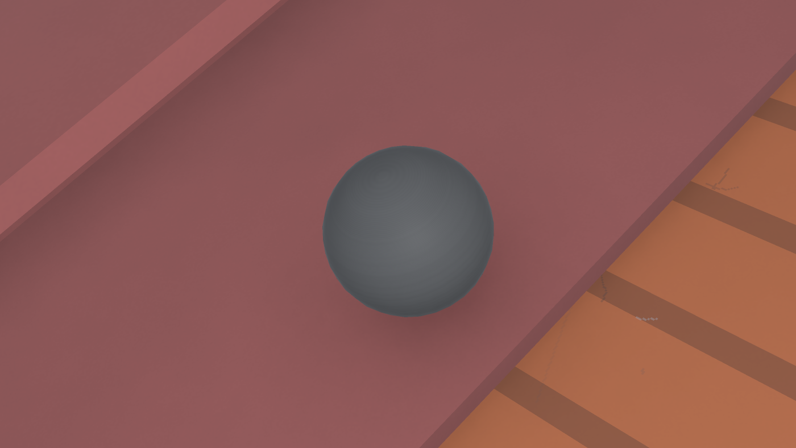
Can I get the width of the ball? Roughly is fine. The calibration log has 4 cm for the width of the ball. 4 cm
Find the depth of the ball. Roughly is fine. about 24 cm
